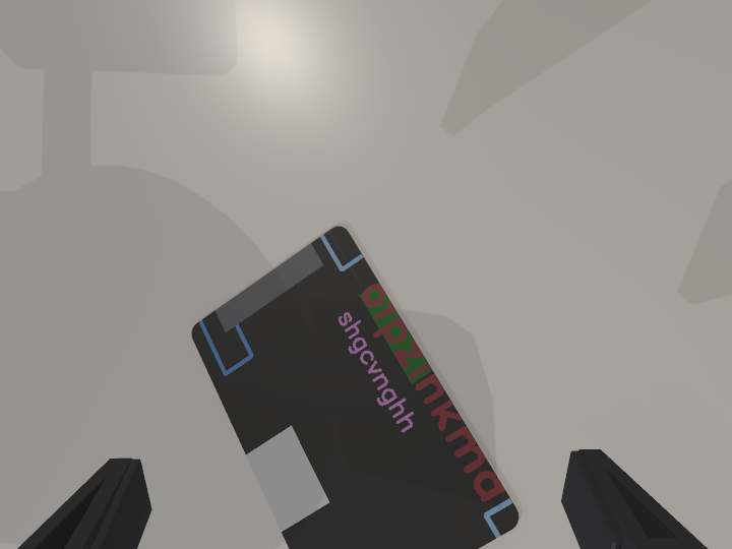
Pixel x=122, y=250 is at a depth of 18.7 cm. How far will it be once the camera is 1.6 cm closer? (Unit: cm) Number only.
17.1
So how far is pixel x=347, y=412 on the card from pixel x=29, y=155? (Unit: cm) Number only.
14.9
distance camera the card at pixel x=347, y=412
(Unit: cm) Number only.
15.3
